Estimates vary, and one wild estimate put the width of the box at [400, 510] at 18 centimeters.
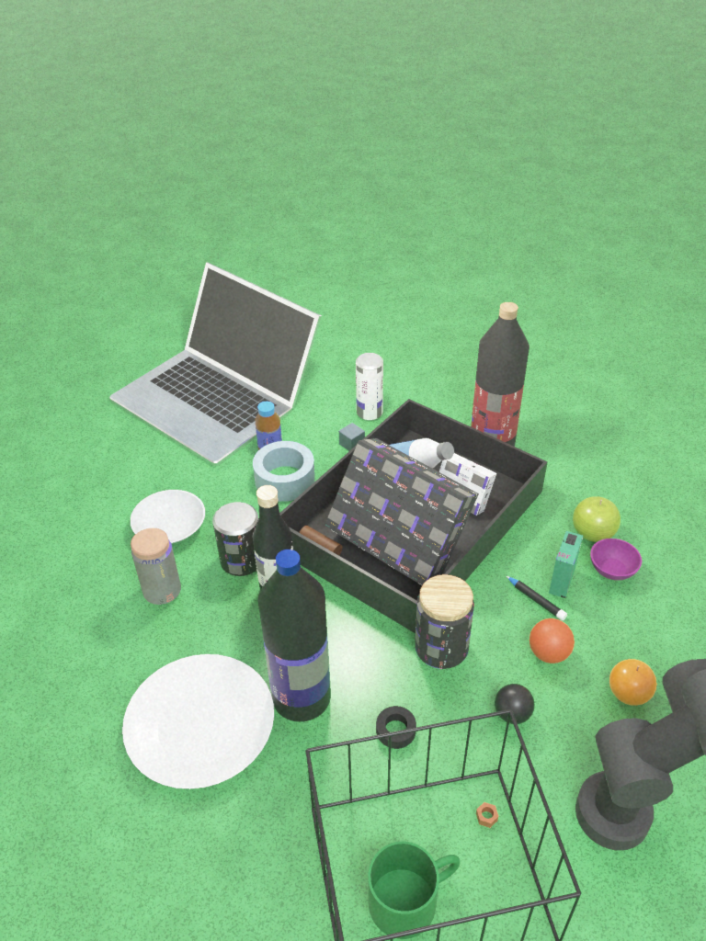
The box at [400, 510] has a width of 21 centimeters.
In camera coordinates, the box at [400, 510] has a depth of 143 centimeters.
